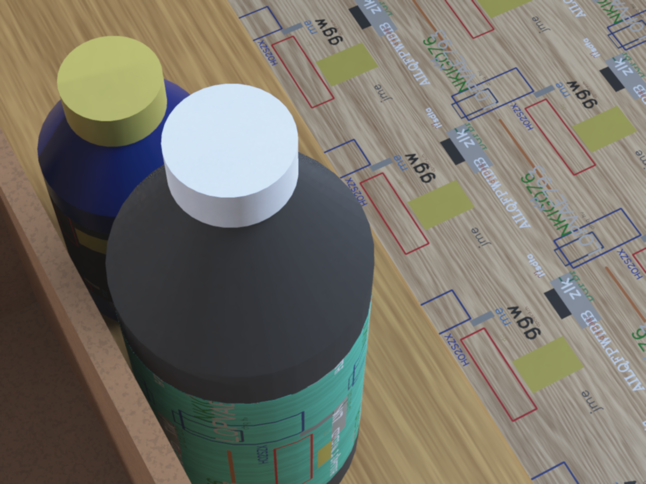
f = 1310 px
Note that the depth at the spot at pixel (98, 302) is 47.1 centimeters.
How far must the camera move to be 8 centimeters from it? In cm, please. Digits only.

39.1

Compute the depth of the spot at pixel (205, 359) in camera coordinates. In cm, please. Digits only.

33

